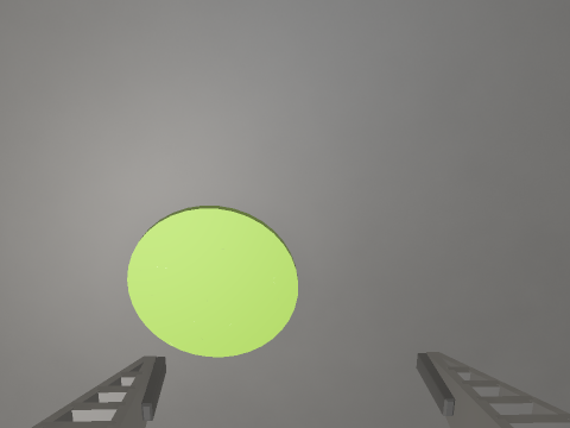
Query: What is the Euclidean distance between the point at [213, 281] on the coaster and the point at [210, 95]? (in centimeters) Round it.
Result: ~9 cm
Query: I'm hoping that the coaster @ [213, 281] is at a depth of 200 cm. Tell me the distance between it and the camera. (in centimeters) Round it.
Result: ~26 cm
